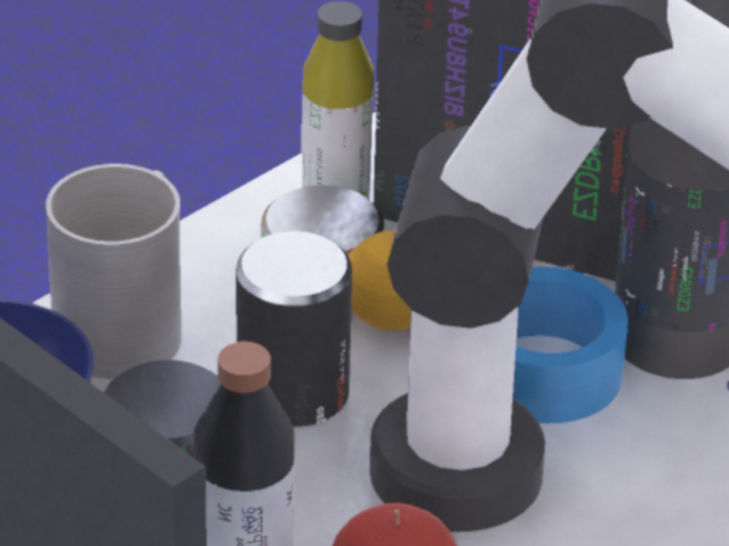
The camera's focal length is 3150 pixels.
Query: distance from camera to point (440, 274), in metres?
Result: 1.85 m
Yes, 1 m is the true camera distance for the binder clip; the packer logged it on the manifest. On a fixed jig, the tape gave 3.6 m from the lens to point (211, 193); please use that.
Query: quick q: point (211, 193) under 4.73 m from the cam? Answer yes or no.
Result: Yes
